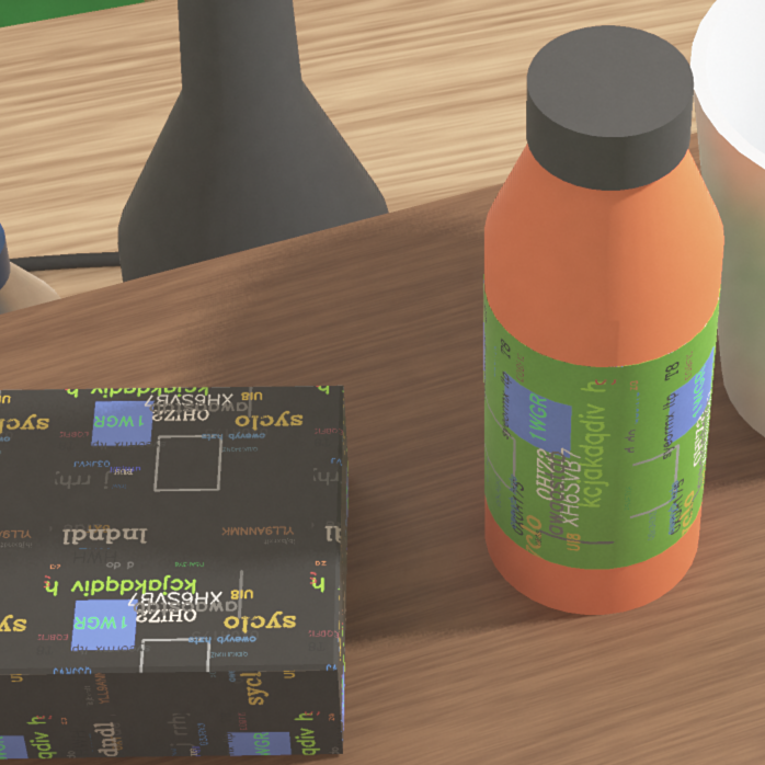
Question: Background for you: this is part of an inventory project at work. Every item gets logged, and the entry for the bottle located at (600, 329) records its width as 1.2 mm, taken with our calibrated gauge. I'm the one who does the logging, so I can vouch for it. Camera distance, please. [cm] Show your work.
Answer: 1.2 mm can't be right, so I'll go by the picture.
Actual span ≈ 4.4 cm
Edges: (484, 320), (717, 320)
Apparent span = 717 − 484 = 233 px
Focal length ≈ 2900 px
Distance = focal length × actual span ÷ apparent span = 2900 × 4.4 ÷ 233 = 54.8 cm
